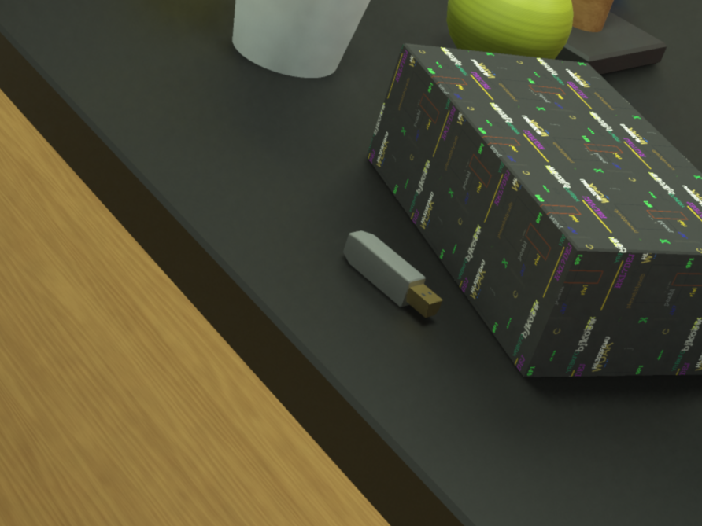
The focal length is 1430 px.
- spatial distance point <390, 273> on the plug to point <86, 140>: 16 centimetres
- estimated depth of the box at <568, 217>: 55 centimetres
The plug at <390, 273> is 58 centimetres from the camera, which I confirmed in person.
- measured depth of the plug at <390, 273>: 58 centimetres
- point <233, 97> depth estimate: 70 centimetres
